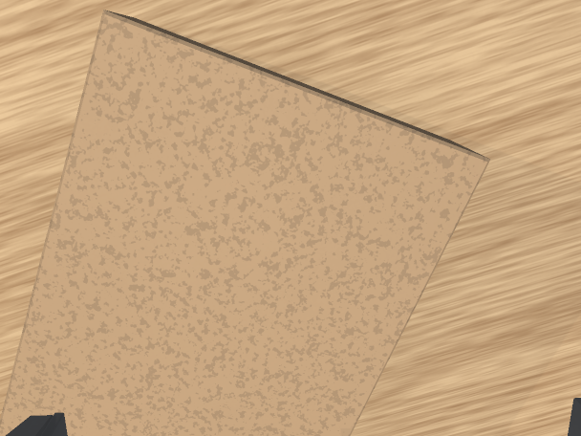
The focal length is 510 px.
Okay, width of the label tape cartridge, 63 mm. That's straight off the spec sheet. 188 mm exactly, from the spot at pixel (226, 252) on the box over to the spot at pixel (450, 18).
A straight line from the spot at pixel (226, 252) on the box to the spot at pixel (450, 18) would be 188 mm long.
